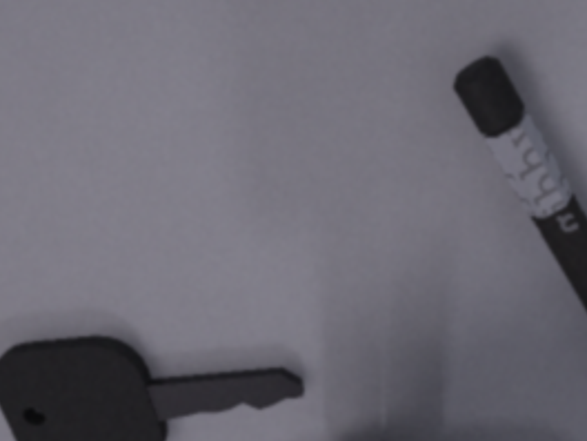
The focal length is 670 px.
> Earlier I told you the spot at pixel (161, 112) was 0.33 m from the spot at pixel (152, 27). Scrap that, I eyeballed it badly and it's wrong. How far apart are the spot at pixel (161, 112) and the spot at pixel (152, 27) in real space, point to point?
0.012 m
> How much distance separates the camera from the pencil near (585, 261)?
0.093 m
